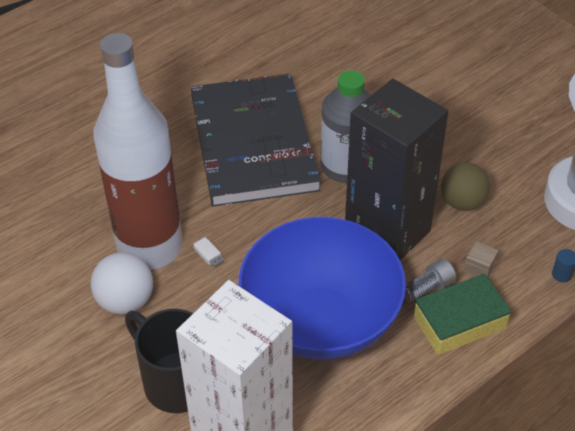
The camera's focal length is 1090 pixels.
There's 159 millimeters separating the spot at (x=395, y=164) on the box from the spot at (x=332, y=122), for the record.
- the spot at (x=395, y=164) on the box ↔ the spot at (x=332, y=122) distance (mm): 159
